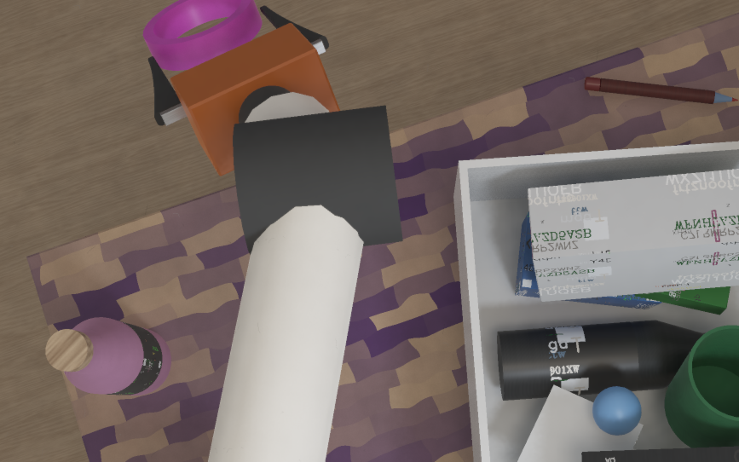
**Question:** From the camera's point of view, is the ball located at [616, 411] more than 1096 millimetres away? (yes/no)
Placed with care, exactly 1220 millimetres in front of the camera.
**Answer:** Yes.

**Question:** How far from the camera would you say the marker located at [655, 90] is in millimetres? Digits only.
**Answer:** 1381

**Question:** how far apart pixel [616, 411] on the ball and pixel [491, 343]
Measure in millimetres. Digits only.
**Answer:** 186

